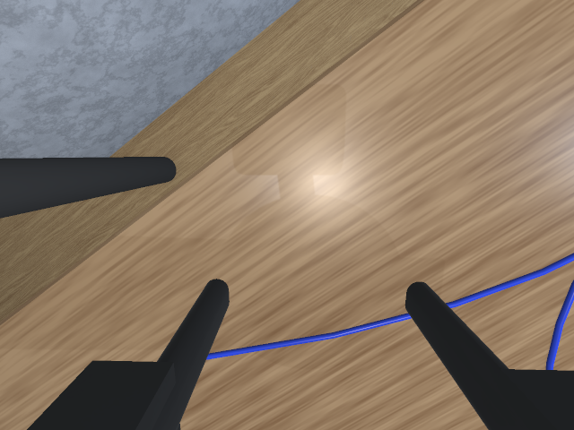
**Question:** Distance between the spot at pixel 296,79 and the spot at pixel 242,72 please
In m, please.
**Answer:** 0.177 metres

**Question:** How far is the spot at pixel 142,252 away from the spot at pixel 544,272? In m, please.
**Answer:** 0.197 metres

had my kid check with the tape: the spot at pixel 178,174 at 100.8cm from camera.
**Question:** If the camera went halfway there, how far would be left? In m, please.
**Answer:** 0.504 metres

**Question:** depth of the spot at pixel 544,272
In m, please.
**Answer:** 0.138 metres

